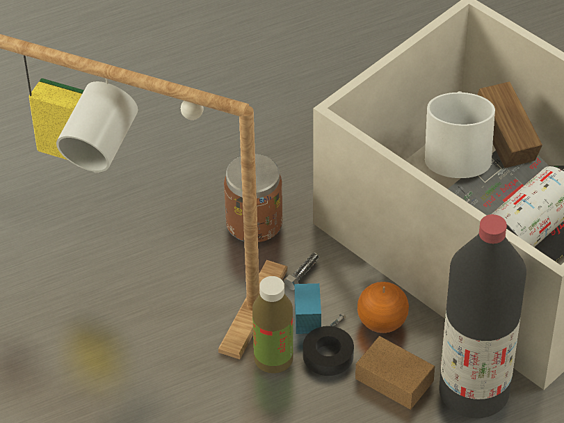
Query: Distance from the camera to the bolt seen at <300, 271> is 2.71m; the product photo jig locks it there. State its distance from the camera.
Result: 2.71m.
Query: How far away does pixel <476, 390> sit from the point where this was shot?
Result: 2.5m.
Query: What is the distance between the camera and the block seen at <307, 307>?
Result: 2.62m.
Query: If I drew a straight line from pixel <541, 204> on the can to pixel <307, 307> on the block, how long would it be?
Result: 0.37m.
